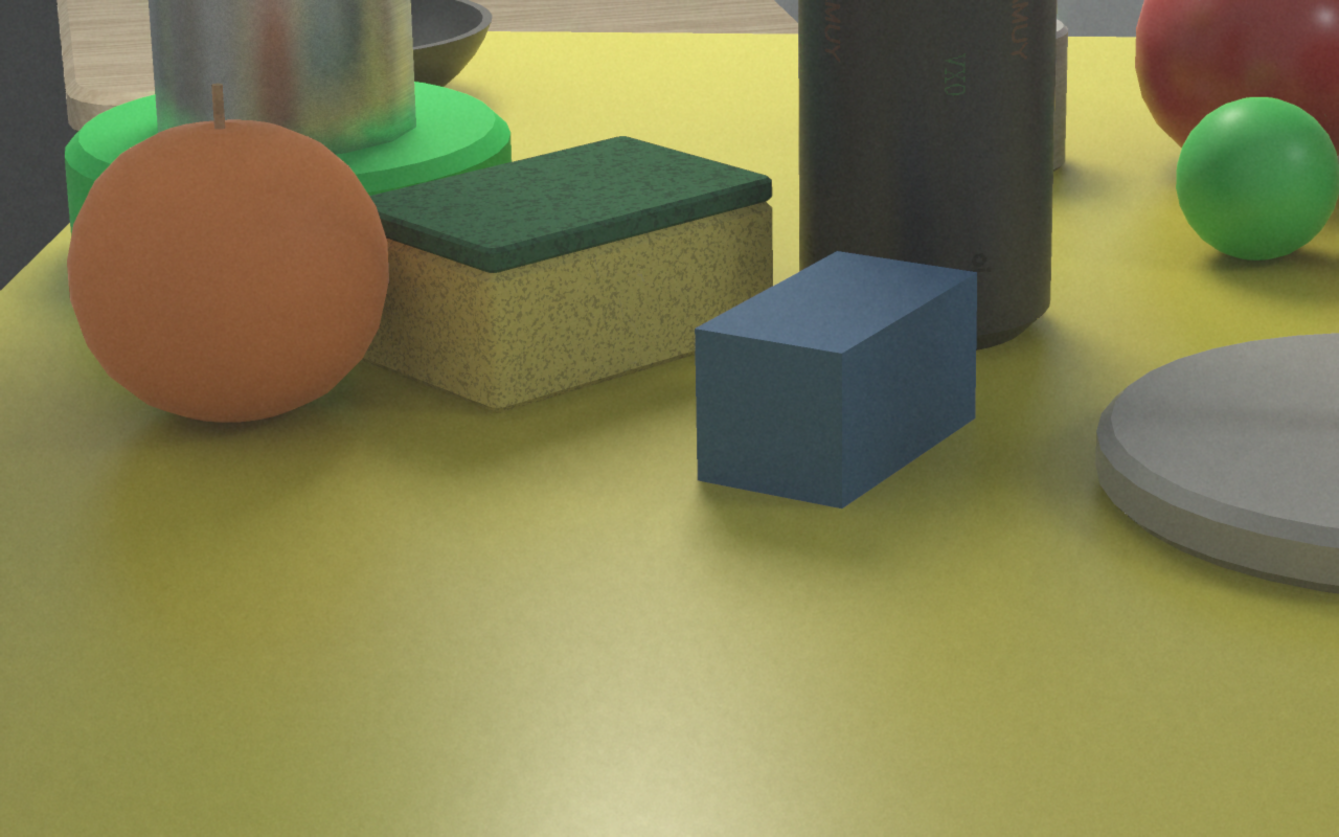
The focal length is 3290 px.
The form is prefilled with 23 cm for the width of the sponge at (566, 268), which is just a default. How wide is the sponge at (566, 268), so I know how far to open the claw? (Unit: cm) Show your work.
Depth: about 80.0 cm
Edges: (381, 317), (773, 223)
Size in pixels = sqrt((773 - 381)^2 + (317 - 223)^2) = 403 px
True size = depth * size in pixels / focal length = 80.0 * 403 / 3290 = 9.8 cm
